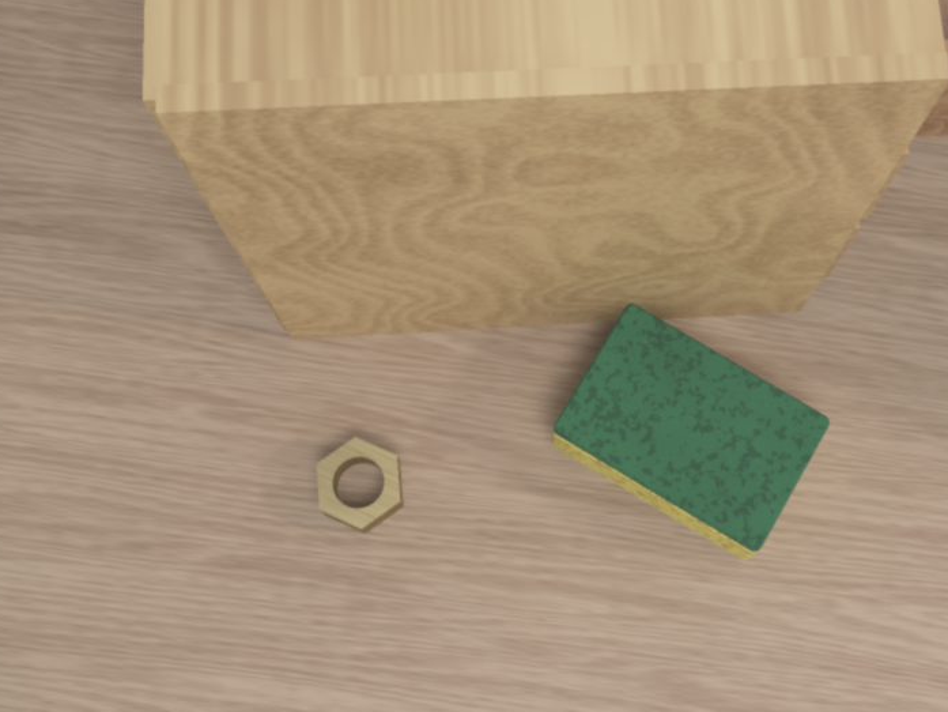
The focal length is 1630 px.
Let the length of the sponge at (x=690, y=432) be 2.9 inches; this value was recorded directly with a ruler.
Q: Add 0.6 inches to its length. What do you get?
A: 3.5 inches
